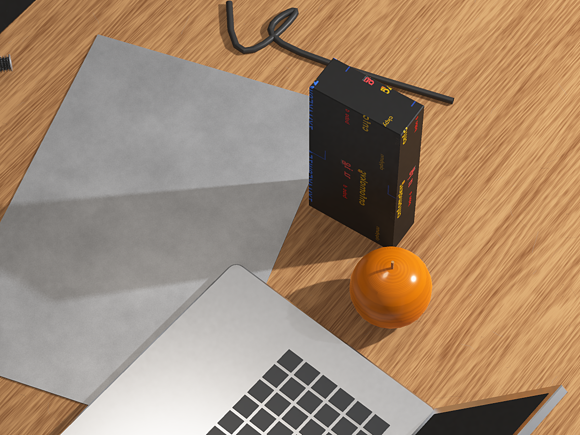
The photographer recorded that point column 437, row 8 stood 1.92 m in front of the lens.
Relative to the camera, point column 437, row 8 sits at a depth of 1.92 m.
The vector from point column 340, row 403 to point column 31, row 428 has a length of 0.26 m.
